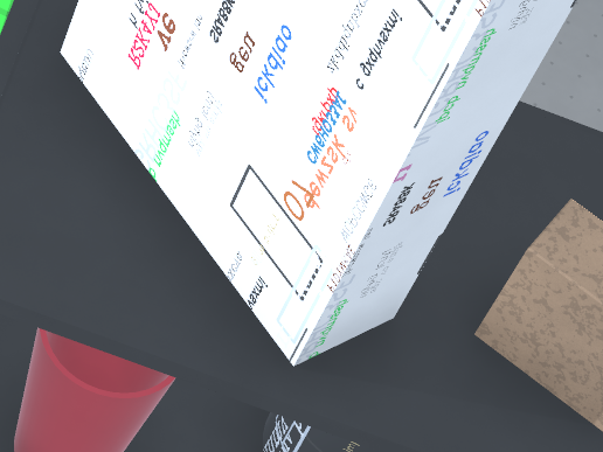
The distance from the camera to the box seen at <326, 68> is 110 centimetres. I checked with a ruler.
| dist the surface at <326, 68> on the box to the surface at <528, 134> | 23 centimetres. |
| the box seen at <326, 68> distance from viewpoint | 110 centimetres. |
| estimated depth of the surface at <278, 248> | 117 centimetres. |
